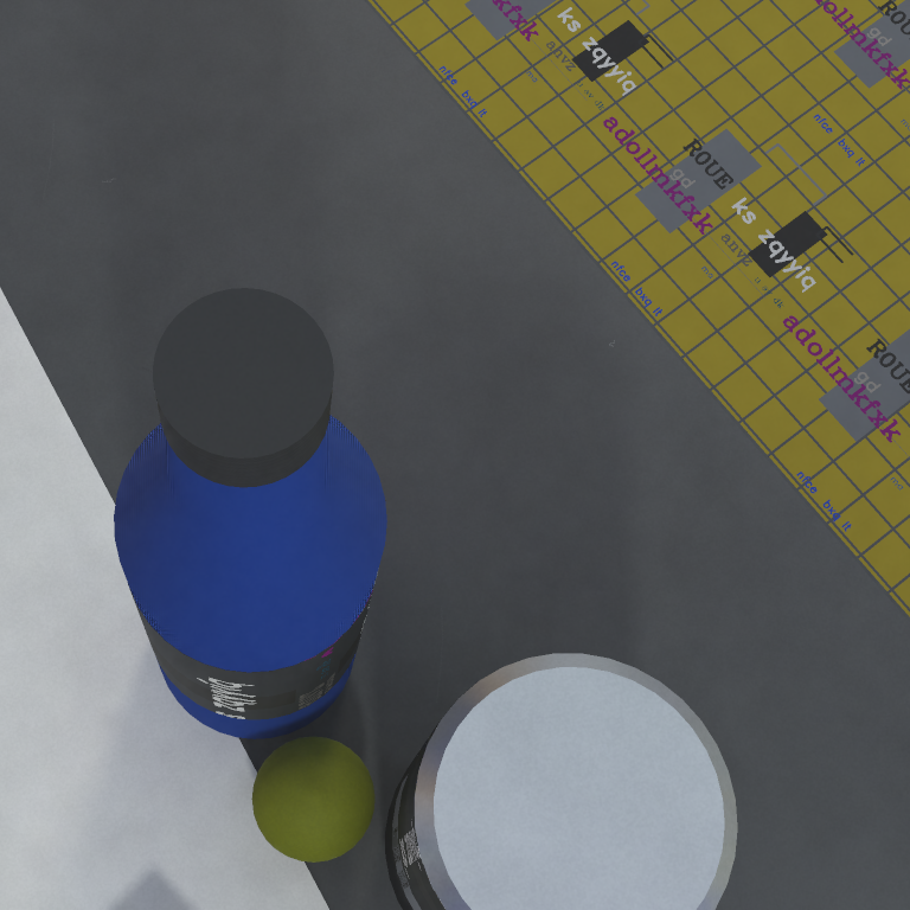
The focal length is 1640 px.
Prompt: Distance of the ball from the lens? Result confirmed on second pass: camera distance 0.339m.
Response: 0.339m

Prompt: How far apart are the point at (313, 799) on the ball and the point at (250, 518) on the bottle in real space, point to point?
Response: 0.125m

